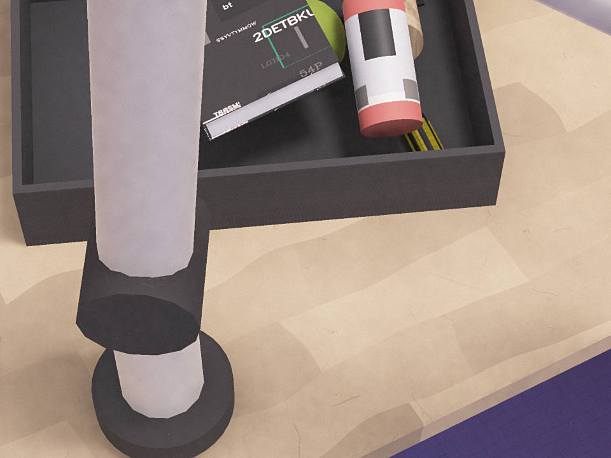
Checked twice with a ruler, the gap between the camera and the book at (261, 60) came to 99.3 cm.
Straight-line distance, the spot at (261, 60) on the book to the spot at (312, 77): 3.7 cm.
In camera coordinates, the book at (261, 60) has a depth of 99.3 cm.
